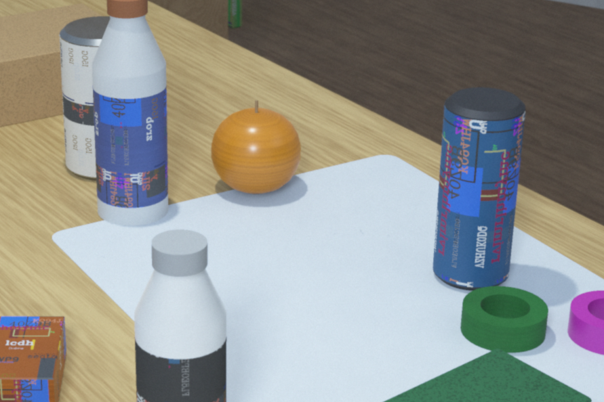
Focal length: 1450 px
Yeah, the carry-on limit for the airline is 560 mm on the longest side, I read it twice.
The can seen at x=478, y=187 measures 52 mm across.
